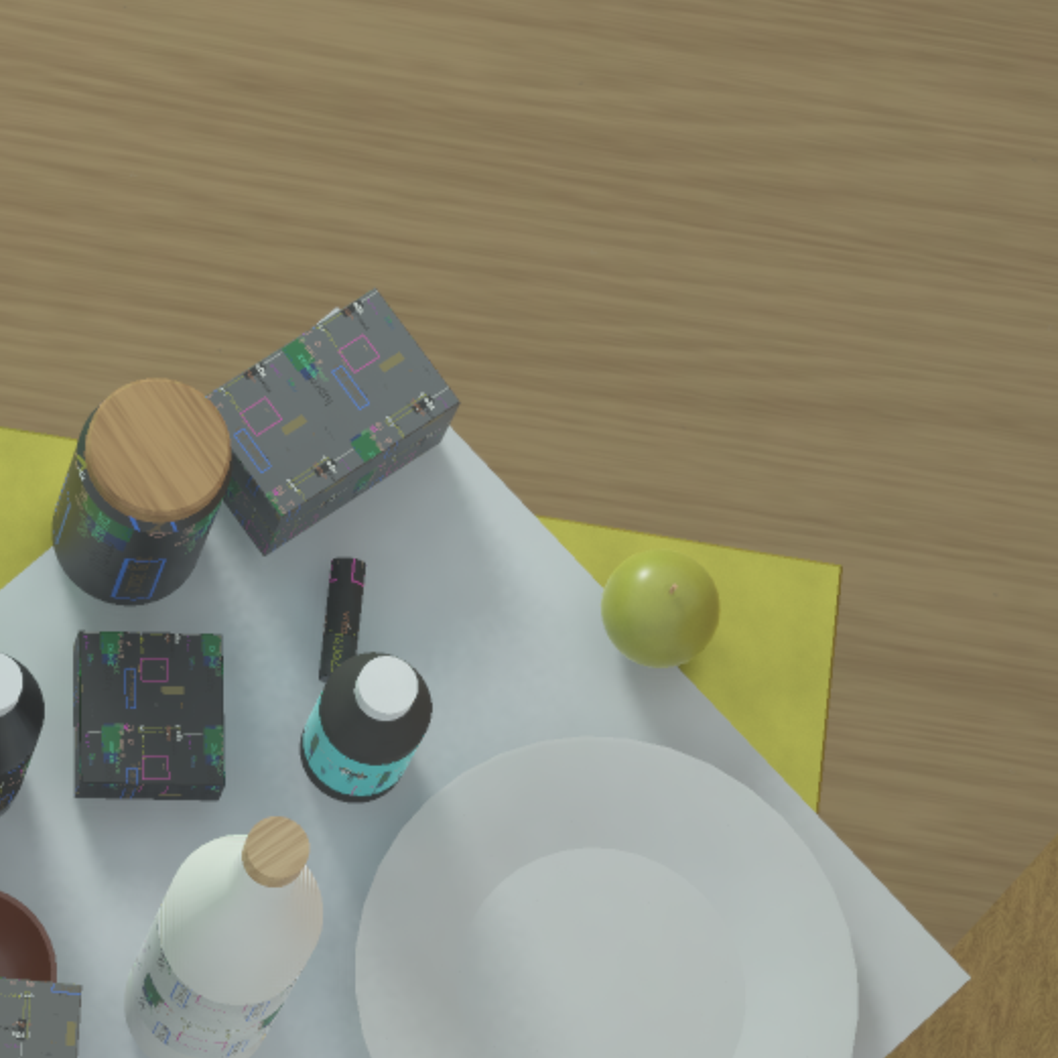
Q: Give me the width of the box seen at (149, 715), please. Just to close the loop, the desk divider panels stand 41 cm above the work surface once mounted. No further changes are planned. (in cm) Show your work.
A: Depth: about 343.2 cm
Endpoints: (74, 715), (222, 715)
Size in pixels = 222 - 74 = 148 px
Focal length: about 6690 px
Real size = depth * size in pixels / focal length = 343.2 * 148 / 6690 = 7.6 cm
